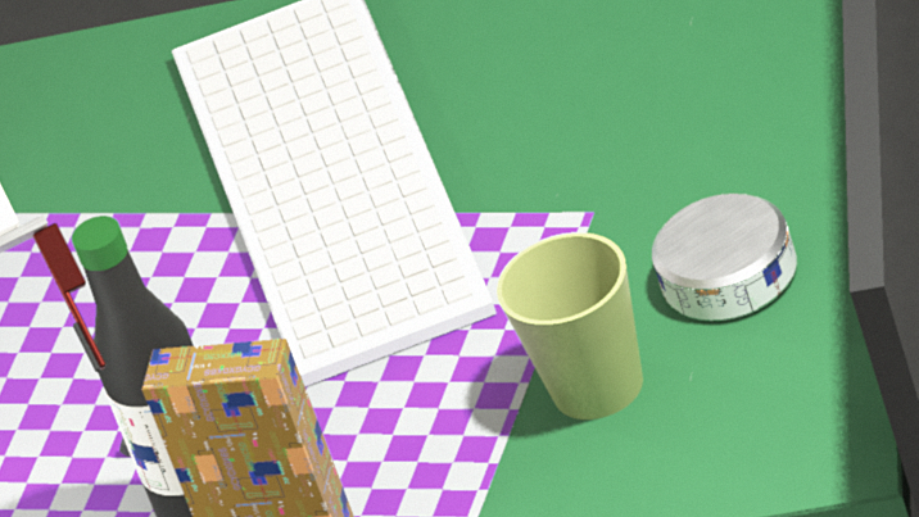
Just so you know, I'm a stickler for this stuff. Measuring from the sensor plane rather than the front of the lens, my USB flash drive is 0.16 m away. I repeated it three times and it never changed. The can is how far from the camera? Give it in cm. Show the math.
True size ≈ 8.4 cm
Opposite edges: (659, 277), (790, 236)
Apparent size = √((790 − 659)² + (277 − 236)²) = 137 px
Focal length ≈ 6990 px
Depth = focal length × true size ÷ apparent size = 6990 × 8.4 ÷ 137 = 428.6 cm
